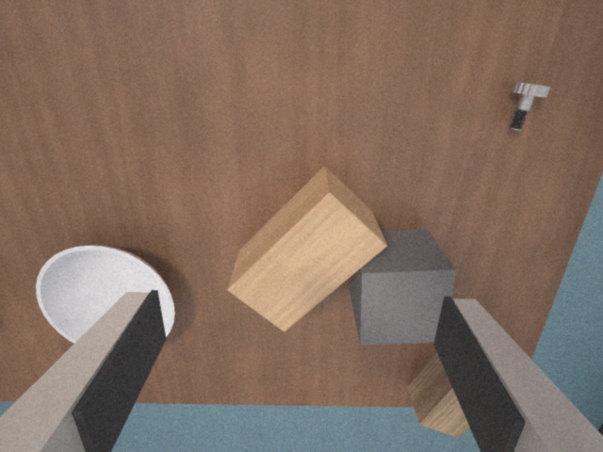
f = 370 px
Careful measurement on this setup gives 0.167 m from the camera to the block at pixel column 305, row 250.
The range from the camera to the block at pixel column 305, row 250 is 0.167 m.
